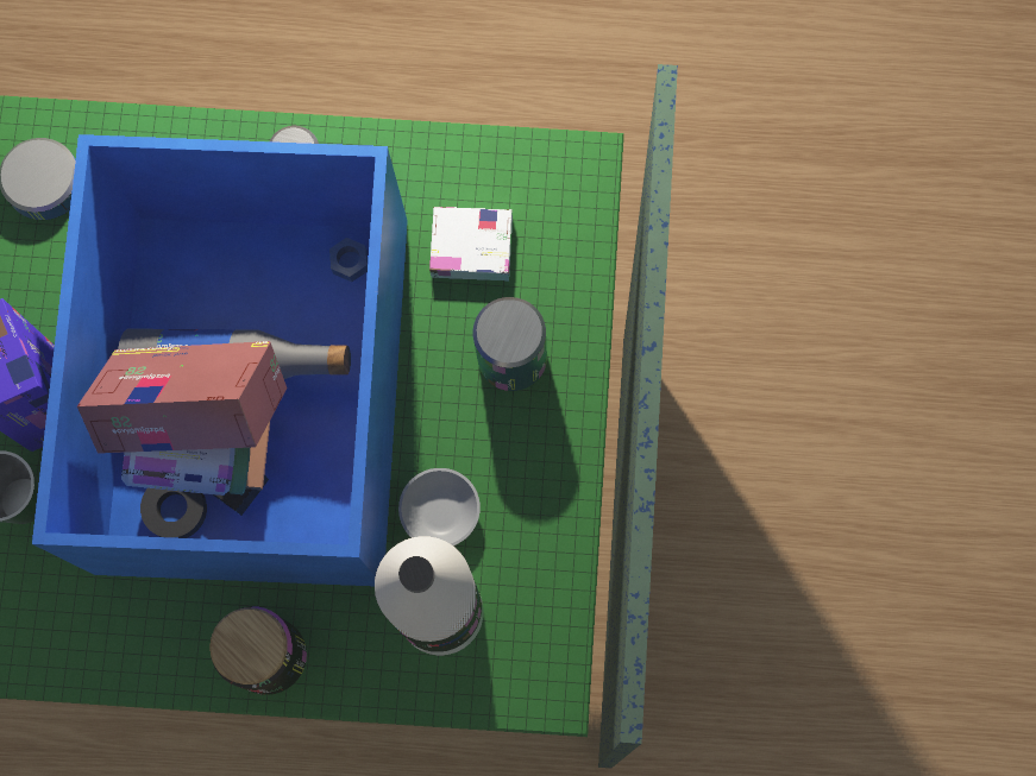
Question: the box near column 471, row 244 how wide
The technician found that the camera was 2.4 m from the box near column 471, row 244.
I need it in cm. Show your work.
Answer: Distance from the camera ~ 240.0 cm (as stated)
Opposite edges: (432, 242), (510, 245)
Span in the image = sqrt((510 - 432)**2 + (245 - 242)**2) = 78 px
Focal length ~ 1750 px
Physical span = distance from the camera * span in the image / focal length = 240.0 * 78 / 1750 = 10.7 cm
